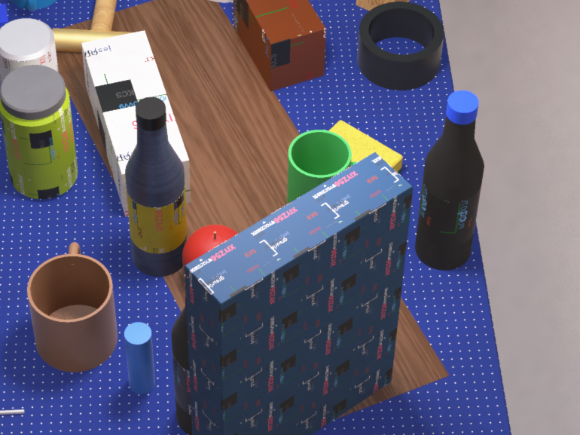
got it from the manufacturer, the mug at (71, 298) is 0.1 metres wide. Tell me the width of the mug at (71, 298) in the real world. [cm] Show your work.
Physical size = 10.0 cm, as given
So the width is 10.0 cm.
